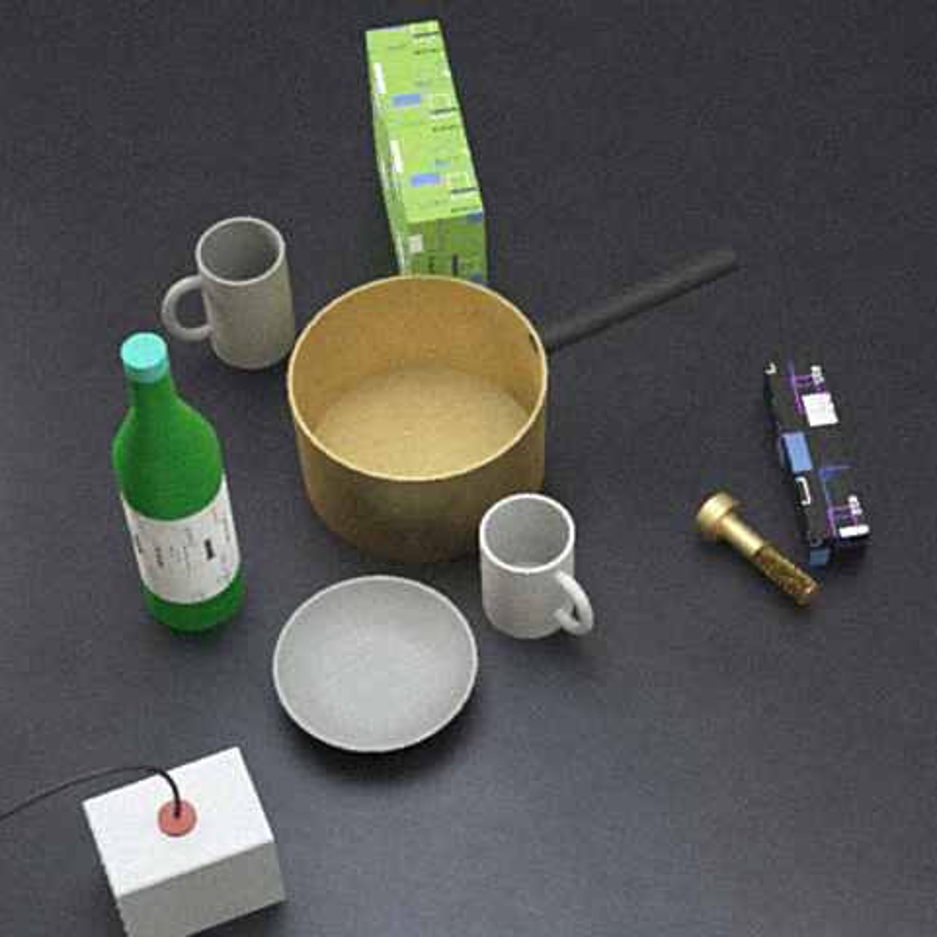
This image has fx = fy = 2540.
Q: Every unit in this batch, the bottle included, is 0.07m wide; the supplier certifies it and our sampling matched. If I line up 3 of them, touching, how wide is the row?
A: 0.21m
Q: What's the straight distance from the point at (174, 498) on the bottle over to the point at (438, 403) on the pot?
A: 0.31m
